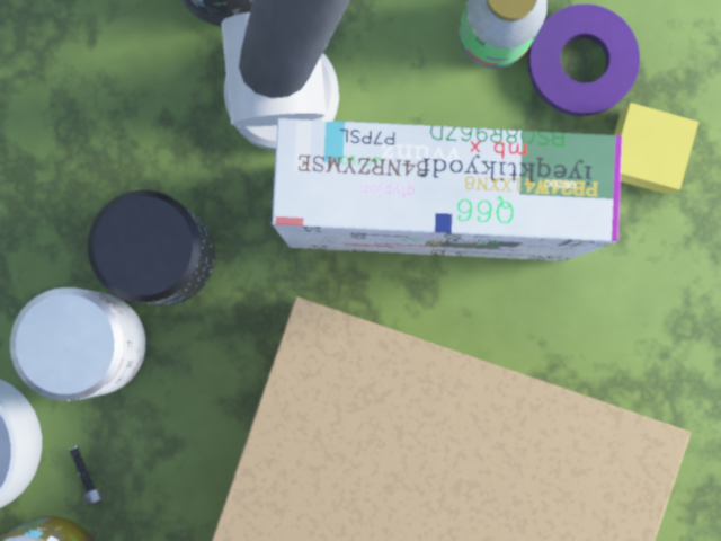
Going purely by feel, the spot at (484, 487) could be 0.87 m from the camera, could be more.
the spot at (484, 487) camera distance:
1.113 m.
